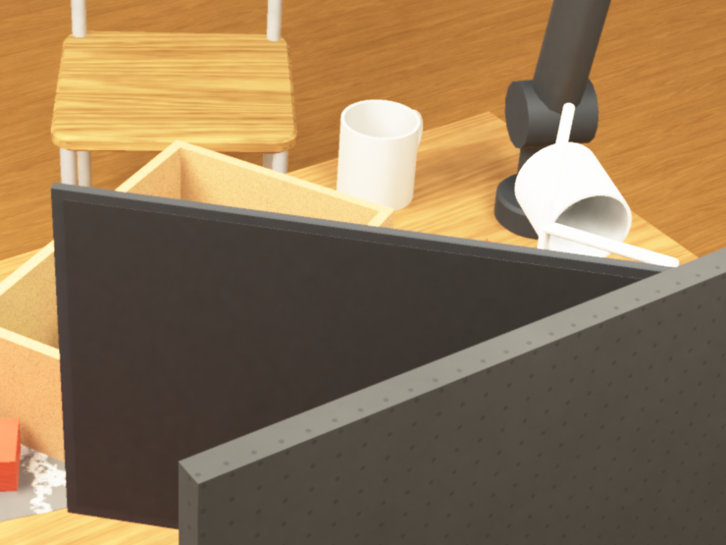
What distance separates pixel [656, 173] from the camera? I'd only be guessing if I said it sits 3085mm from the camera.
3908mm
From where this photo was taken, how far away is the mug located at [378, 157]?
1903mm
